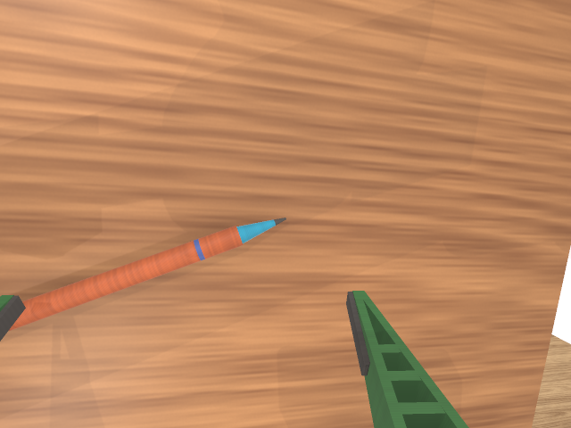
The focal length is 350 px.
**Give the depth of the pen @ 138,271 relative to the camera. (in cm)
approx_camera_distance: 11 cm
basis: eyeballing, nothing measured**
11.2 cm

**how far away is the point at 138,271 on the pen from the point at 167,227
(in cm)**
1.7 cm

